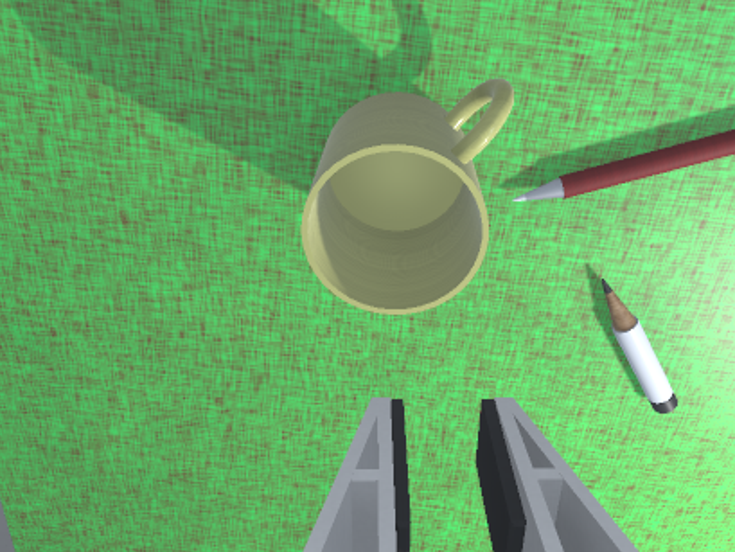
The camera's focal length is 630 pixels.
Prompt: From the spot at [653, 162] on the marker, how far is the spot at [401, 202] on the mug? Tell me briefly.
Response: That's roughly 14.4 cm.

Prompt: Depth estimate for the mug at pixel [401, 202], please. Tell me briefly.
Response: It's about 37.9 cm away.

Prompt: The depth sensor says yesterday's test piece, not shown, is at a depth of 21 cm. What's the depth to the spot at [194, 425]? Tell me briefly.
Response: Around 48 cm.

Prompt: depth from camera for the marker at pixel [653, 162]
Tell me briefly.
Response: The depth is 35 cm.

